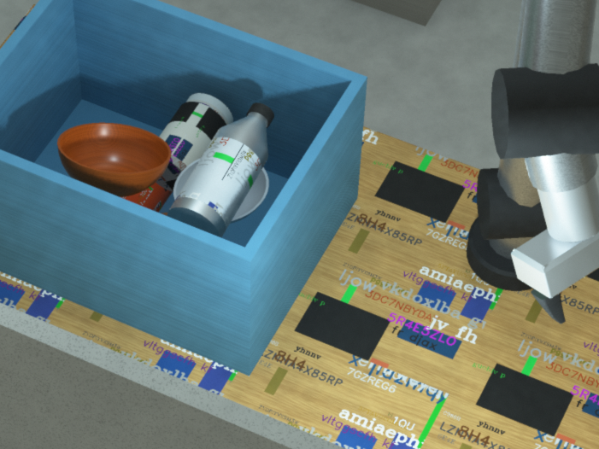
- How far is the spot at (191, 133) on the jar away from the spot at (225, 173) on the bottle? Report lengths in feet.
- I get 0.5 feet.
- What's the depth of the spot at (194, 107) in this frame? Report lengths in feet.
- Estimated at 7.5 feet.
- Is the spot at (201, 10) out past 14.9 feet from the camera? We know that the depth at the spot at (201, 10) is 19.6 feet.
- yes
